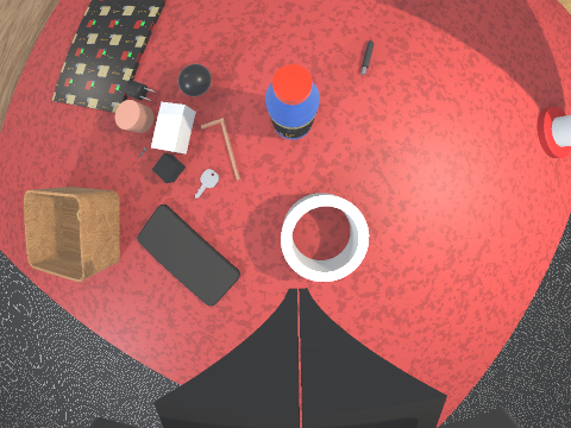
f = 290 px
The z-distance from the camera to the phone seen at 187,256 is 37 centimeters.
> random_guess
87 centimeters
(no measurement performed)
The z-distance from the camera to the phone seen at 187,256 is 37 centimeters.
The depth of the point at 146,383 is 122 centimeters.
